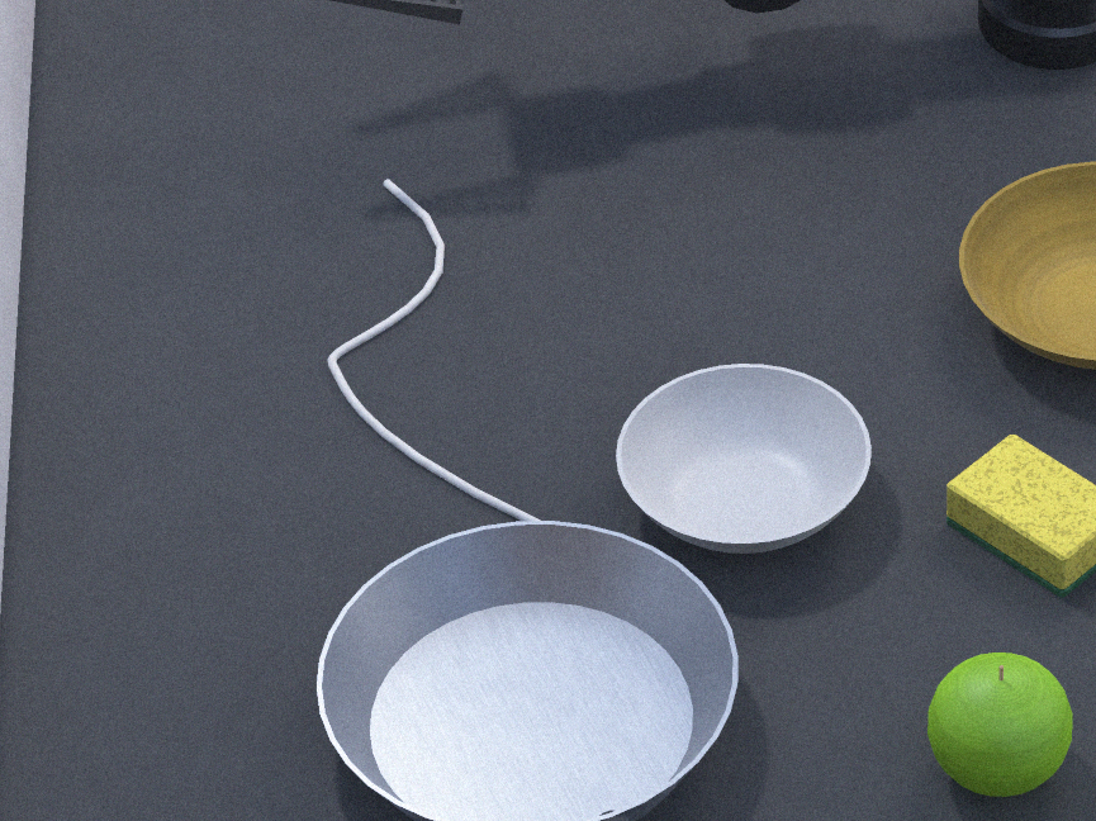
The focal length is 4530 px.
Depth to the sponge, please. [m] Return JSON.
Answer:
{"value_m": 2.67}
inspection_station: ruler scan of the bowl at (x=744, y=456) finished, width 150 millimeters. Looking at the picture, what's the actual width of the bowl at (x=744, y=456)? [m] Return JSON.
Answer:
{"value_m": 0.15}
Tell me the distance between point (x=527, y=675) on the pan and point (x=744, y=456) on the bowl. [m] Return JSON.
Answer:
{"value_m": 0.22}
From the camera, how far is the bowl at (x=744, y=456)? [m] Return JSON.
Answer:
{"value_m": 2.73}
